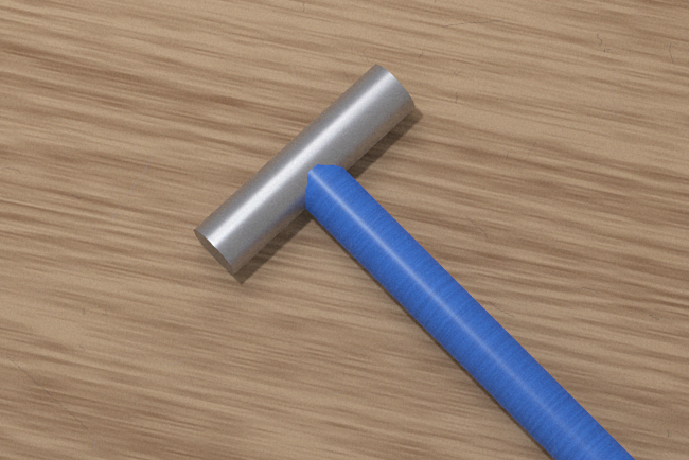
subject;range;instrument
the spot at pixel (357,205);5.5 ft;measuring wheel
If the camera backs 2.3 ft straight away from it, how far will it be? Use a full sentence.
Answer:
It works out to 7.8 ft.
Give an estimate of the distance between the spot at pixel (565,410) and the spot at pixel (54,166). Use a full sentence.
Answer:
The Euclidean distance from the spot at pixel (565,410) to the spot at pixel (54,166) measures 1.1 ft.
